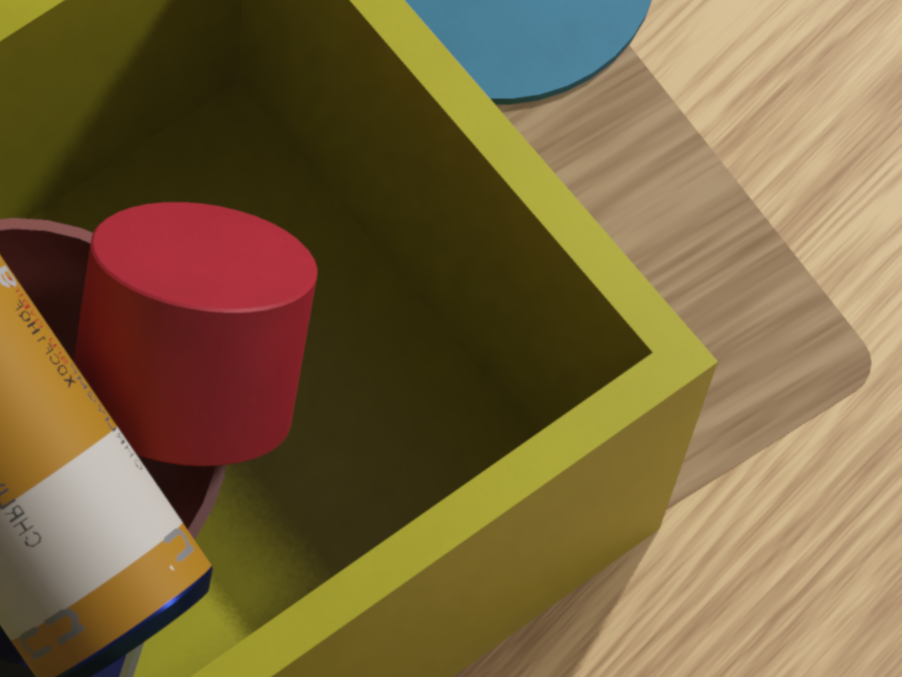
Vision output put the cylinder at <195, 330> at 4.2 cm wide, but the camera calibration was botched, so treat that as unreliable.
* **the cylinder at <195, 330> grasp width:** 5.8 cm
